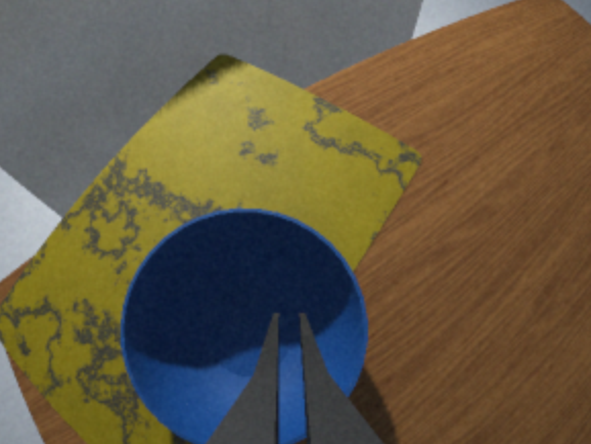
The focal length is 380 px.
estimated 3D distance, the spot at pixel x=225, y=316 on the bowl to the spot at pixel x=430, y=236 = 21 centimetres
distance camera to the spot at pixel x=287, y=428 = 25 centimetres
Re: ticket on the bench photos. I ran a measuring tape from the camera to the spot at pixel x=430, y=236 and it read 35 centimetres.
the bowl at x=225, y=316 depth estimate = 32 centimetres
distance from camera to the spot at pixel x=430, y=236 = 35 centimetres
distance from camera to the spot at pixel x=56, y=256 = 34 centimetres
